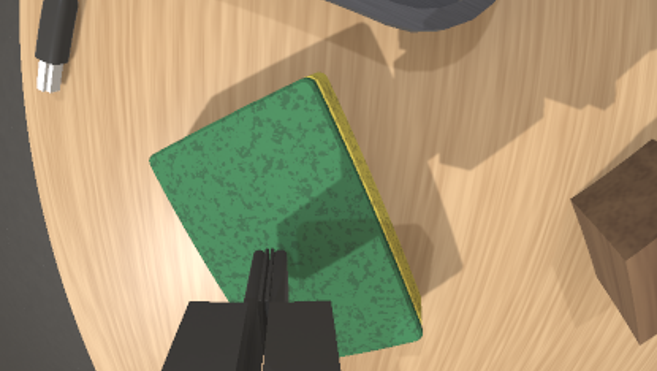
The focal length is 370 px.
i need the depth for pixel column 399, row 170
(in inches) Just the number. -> 5.3
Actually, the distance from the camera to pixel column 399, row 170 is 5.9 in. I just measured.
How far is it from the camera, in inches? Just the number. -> 5.9
